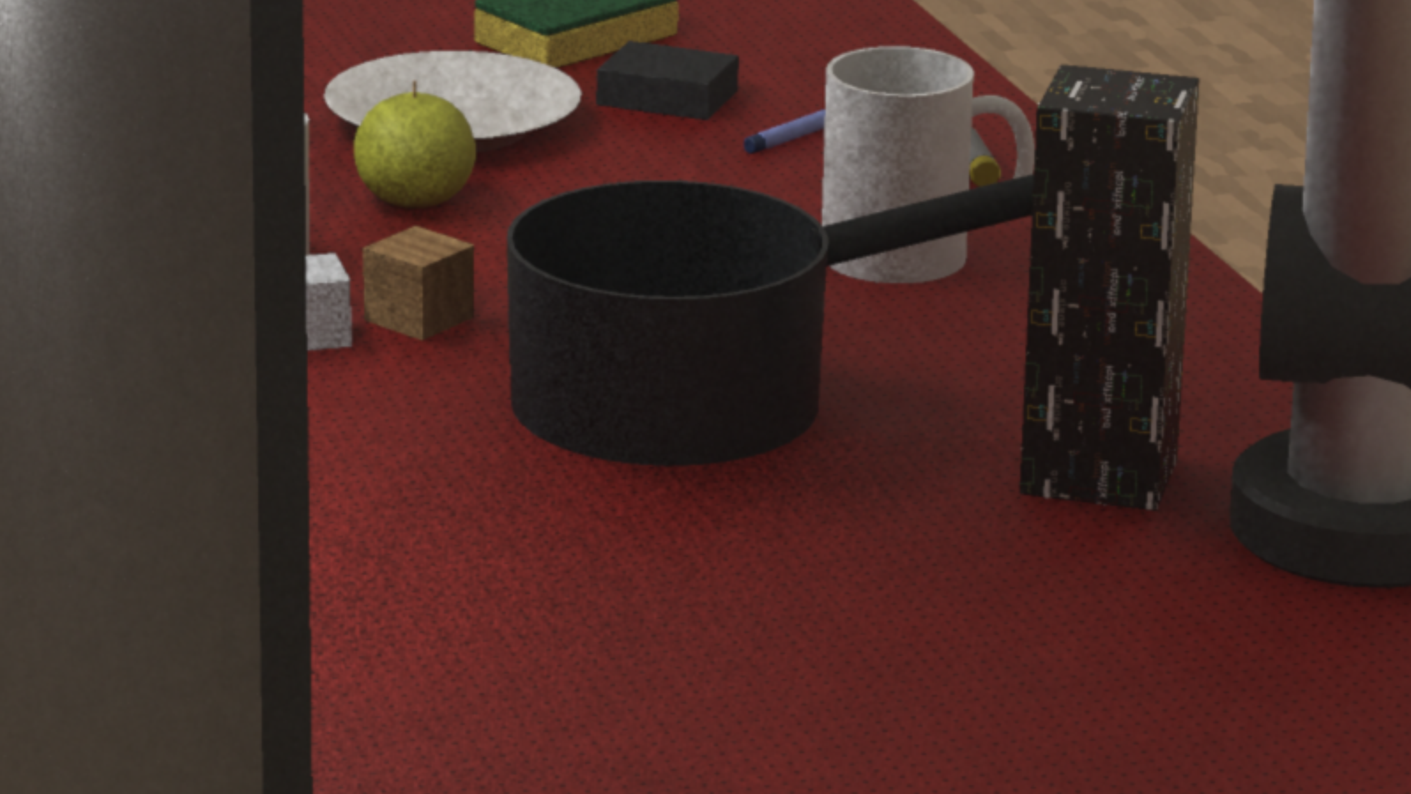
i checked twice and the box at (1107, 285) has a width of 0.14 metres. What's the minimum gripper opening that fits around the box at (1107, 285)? Measured across, the box at (1107, 285) comes to 0.14 metres.
